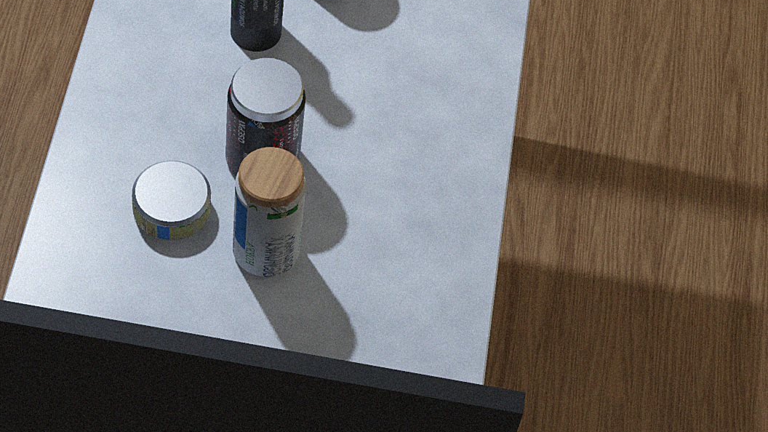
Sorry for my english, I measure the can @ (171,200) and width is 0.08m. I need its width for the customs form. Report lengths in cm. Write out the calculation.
Physical span = 8.0 cm (given)
There's nothing to calculate: the width is 8.0 cm.
